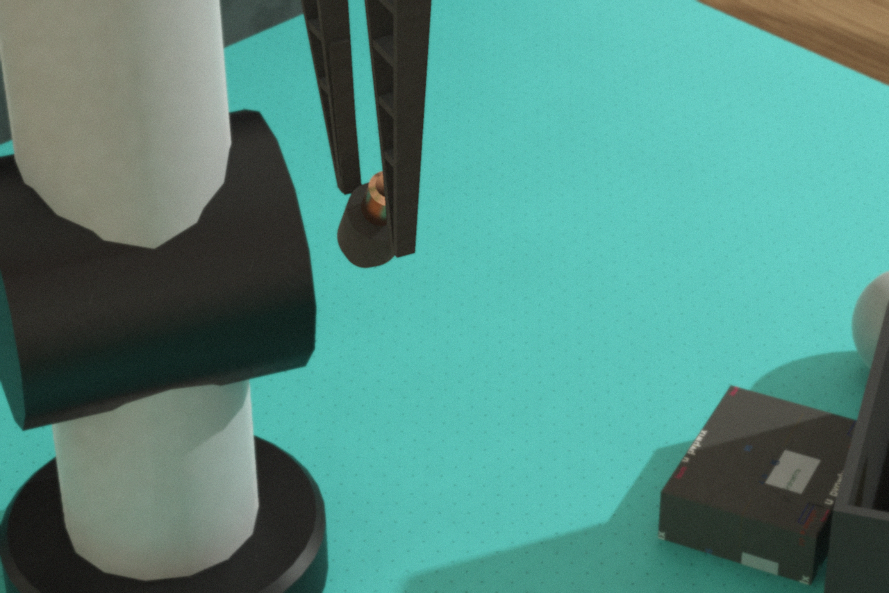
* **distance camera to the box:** 101.3 centimetres
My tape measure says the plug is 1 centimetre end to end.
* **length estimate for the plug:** 1 centimetre
